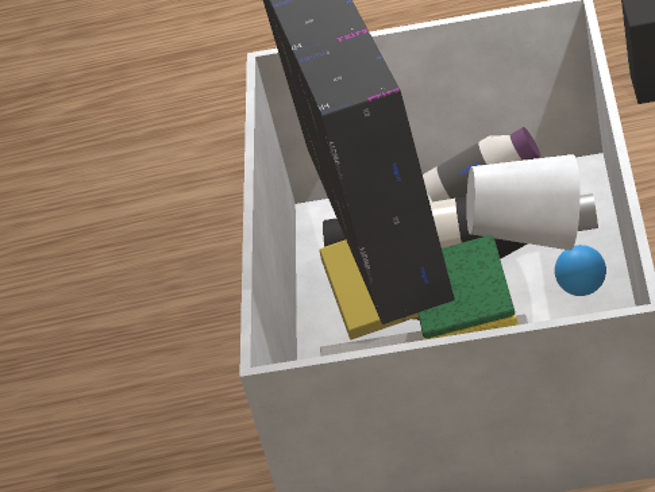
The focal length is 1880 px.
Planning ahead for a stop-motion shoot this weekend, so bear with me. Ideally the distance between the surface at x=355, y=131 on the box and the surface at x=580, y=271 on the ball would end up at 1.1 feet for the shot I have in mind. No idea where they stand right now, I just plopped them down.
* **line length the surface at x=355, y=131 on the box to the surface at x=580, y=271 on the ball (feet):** 1
